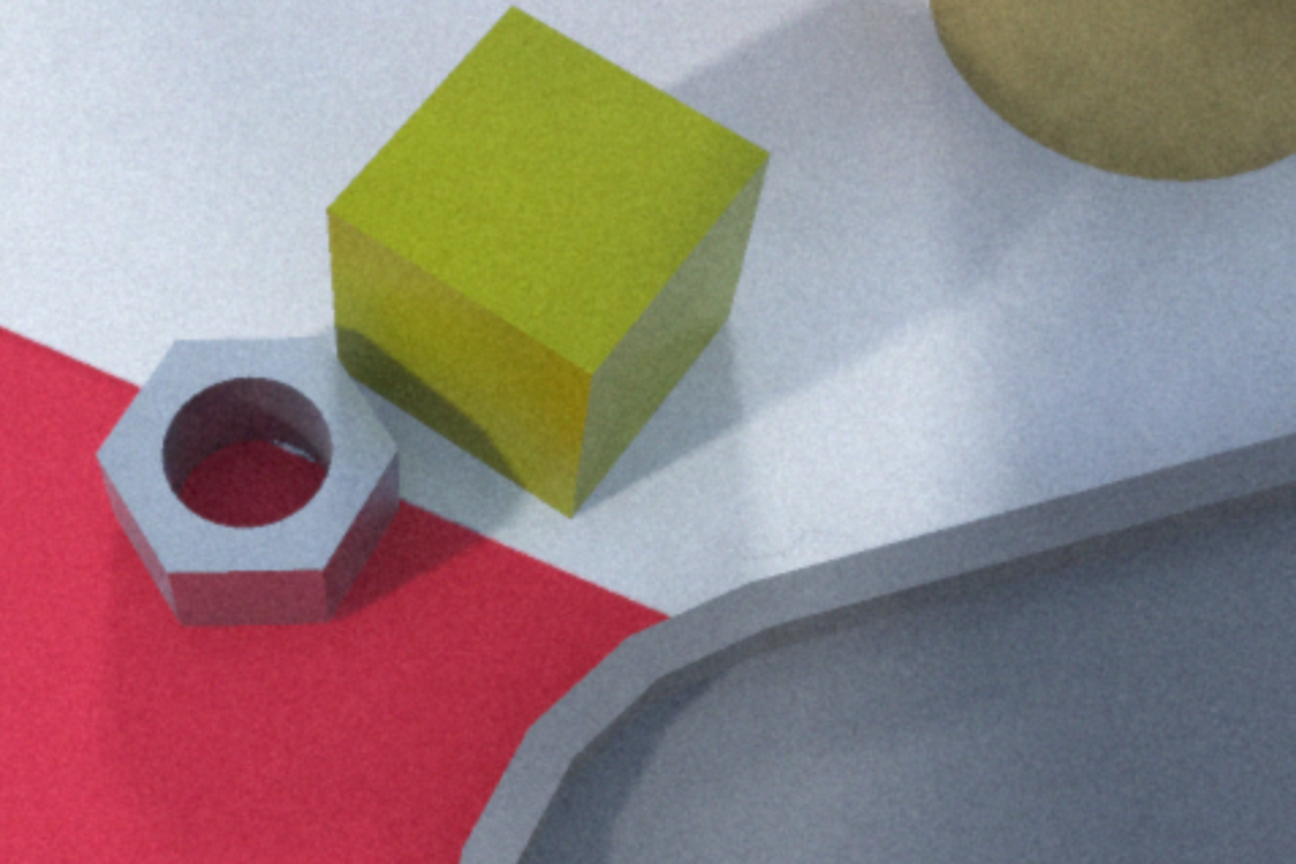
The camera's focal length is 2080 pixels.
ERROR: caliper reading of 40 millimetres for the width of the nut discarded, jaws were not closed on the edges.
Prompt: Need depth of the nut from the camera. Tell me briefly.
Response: The distance from the camera to the nut is 266 millimetres.

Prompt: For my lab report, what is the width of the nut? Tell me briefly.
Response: The nut measures 35 millimetres across.

